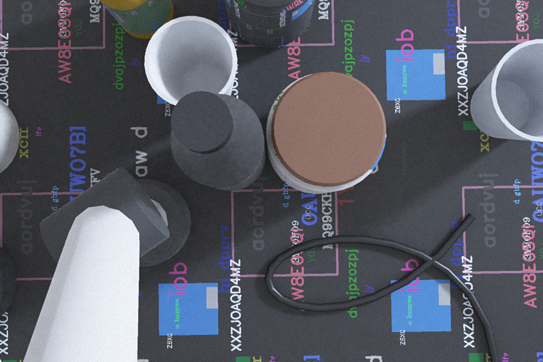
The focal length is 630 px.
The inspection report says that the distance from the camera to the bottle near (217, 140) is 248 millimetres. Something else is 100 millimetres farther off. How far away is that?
It works out to 348 millimetres.
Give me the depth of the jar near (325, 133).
That's 338 millimetres.
